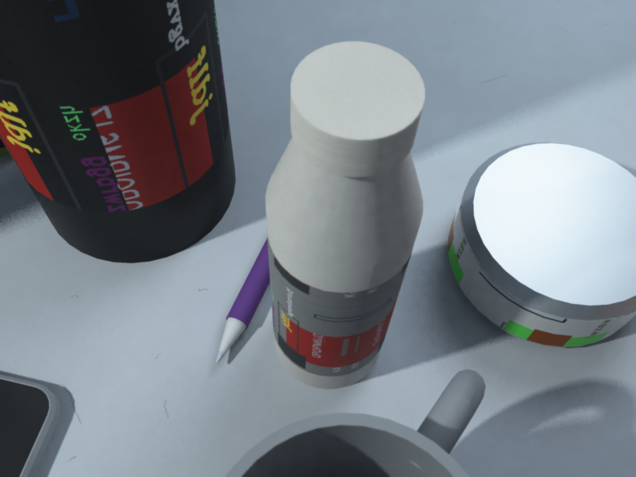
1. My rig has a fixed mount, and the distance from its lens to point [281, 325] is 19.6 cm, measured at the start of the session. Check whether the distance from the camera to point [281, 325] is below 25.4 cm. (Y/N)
Y
